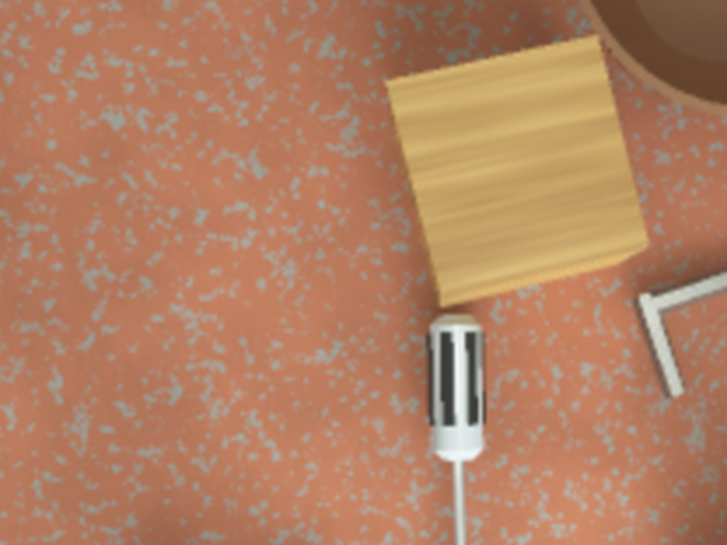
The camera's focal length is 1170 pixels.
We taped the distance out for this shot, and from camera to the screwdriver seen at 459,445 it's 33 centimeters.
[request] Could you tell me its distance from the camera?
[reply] 33 centimeters
